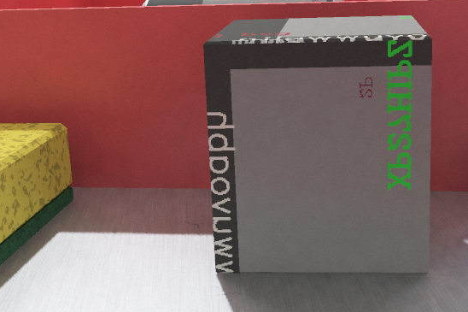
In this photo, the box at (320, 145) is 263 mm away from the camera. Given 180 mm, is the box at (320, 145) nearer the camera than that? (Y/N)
N.
